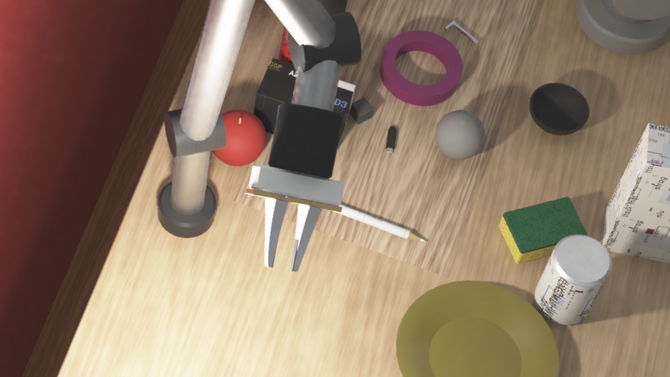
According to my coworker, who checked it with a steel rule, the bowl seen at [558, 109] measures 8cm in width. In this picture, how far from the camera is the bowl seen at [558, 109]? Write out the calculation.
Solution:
Physical size = 8.0 cm (as stated)
Endpoints: (530, 109), (588, 109)
Apparent size = 588 − 530 = 58 px
Focal length ≈ 1740 px
Depth = focal length × physical size ÷ apparent size = 1740 × 8.0 ÷ 58 = 240.0 cm
